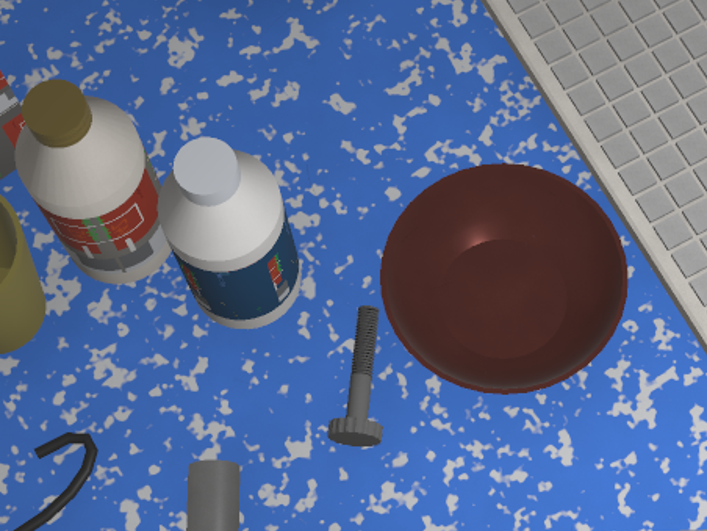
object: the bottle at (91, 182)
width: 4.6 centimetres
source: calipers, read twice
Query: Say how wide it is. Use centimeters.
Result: 4.6 cm
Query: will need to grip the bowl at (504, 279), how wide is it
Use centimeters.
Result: 10.3 cm
